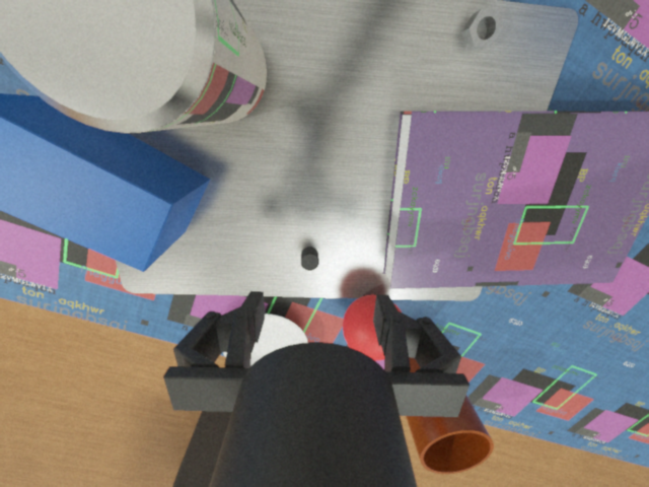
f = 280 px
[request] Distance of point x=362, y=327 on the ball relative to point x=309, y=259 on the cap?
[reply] roughly 7cm
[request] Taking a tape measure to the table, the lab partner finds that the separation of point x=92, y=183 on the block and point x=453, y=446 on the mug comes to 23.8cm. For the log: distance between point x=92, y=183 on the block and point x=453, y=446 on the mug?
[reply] 23.8cm
